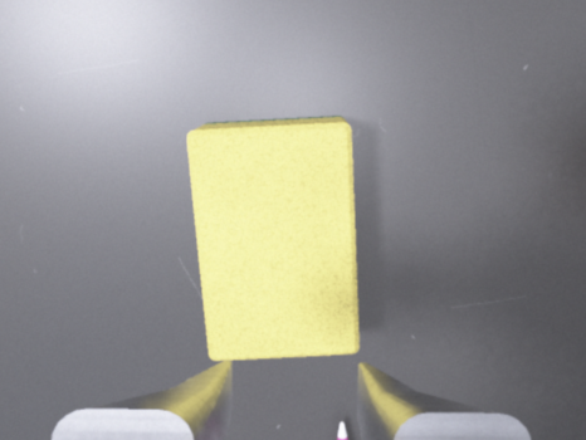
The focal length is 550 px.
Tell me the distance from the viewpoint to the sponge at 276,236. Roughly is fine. The sponge at 276,236 is at a depth of 23 cm.
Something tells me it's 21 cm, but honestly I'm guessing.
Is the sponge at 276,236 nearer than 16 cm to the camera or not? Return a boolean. False
